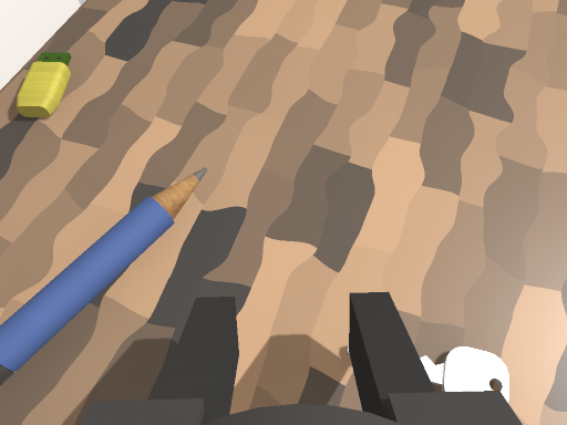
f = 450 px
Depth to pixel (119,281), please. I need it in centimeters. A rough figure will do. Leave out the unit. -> 17
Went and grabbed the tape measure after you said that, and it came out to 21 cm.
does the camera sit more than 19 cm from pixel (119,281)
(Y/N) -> Y
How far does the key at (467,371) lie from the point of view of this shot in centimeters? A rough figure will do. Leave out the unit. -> 18
